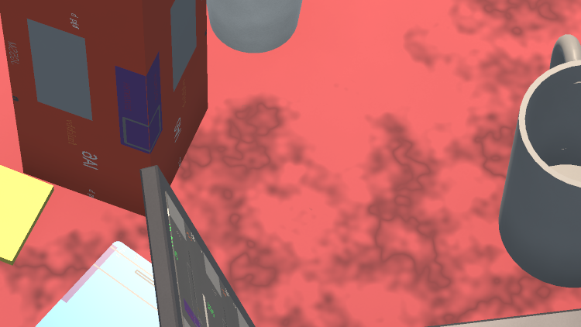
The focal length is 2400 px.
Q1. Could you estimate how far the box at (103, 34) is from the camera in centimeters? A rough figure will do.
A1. 111 cm

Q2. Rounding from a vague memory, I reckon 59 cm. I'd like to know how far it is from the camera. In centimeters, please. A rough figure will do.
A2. 111 cm

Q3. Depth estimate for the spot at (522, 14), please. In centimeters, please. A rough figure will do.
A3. 131 cm

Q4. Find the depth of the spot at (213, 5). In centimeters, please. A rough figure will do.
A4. 127 cm

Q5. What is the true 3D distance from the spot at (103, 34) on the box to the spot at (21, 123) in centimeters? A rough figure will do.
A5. 12 cm

